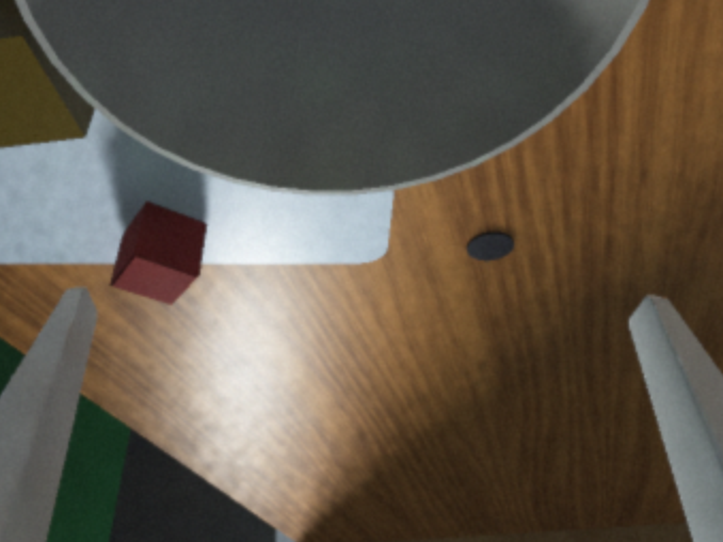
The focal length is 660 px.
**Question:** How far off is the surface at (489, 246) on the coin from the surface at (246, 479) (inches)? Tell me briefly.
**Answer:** Straight line: 17.8 in.

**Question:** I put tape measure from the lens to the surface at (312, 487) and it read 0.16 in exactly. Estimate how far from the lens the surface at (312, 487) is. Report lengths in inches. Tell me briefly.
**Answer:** It looks closer to 28.8 in, so I'd double-check that 0.16 in.

